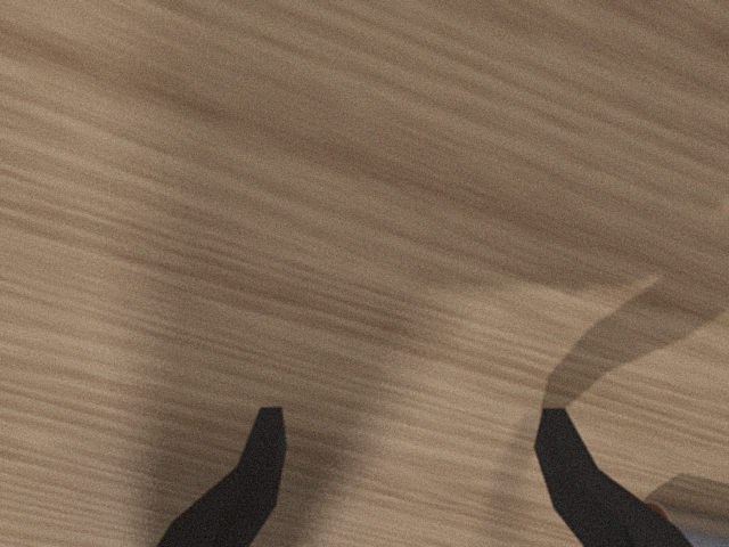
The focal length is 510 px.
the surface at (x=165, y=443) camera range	16 cm
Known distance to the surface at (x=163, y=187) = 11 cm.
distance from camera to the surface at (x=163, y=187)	11 cm
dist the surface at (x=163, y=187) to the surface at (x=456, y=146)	6 cm
